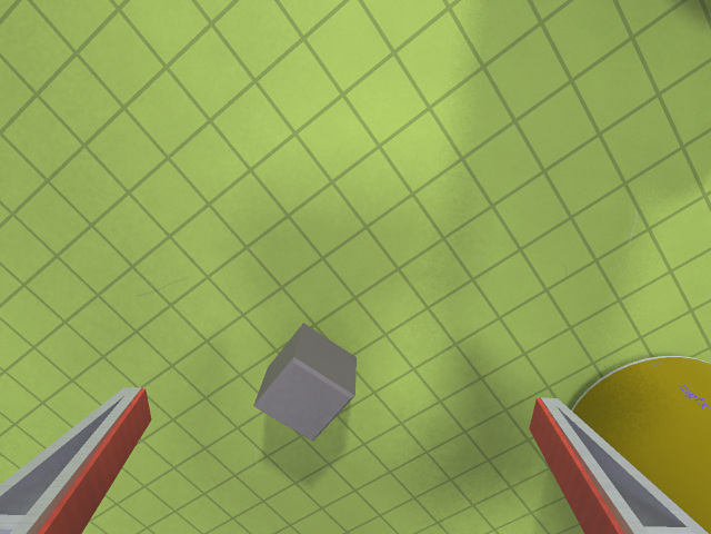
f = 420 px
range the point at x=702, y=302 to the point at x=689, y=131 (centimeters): 6
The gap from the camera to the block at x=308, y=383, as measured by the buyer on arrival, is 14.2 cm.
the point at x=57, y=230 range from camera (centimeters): 15.1
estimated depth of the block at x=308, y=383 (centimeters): 14.2
